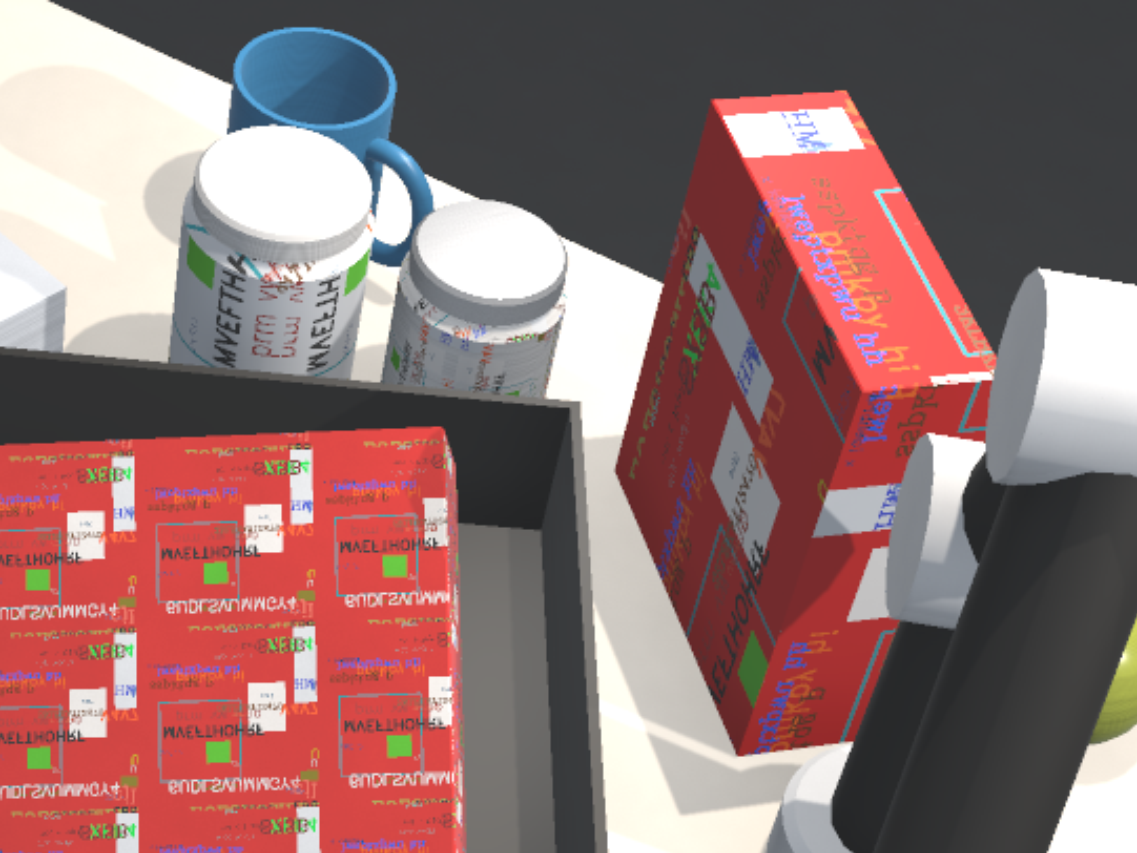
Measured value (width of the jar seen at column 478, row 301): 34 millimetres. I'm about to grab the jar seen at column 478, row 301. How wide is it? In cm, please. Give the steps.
Actual span ≈ 3.4 cm (your figure)
No estimate is needed, so the answer is 3.4 cm.
